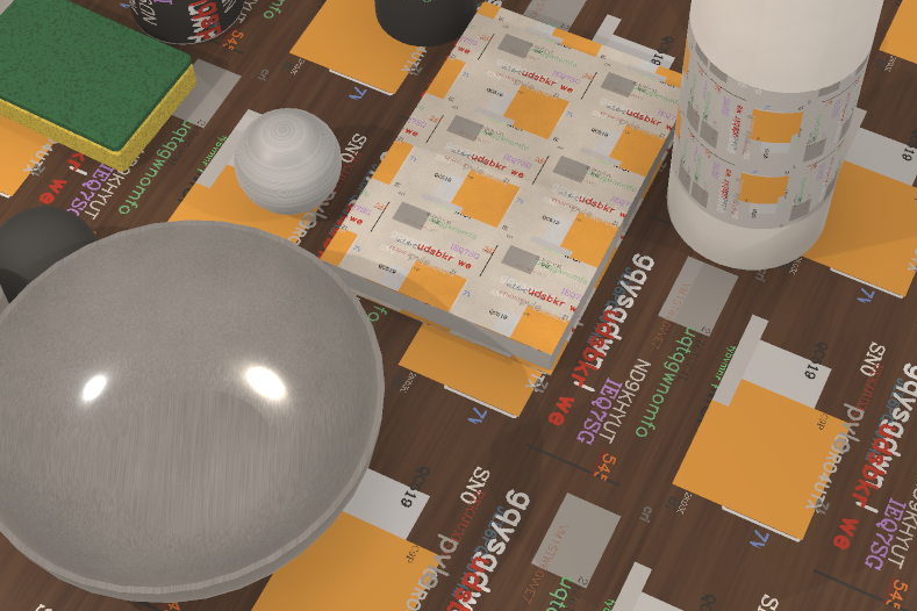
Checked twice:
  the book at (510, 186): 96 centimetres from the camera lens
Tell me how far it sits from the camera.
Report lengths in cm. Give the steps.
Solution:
Distance from the camera ≈ 96.0 cm (from the question)
No estimate is needed, so the answer is 96.0 cm.
